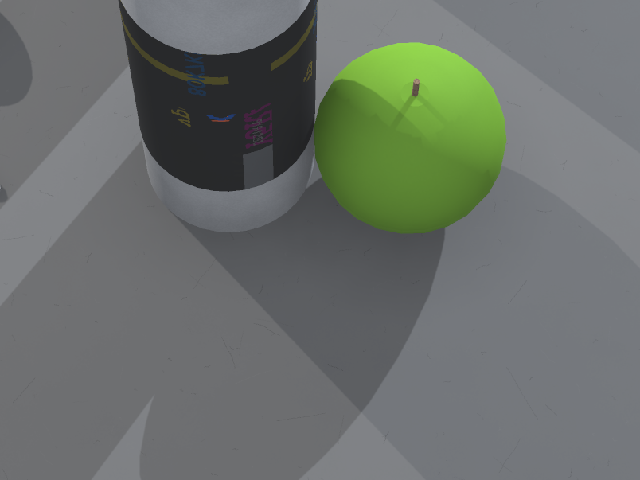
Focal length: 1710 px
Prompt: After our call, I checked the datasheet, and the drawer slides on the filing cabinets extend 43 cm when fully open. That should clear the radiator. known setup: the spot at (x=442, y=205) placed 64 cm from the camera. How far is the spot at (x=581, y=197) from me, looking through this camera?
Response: 69.1 cm

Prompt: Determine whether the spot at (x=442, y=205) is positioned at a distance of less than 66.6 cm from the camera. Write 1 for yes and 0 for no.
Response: 1

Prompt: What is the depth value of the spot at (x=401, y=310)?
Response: 66.9 cm

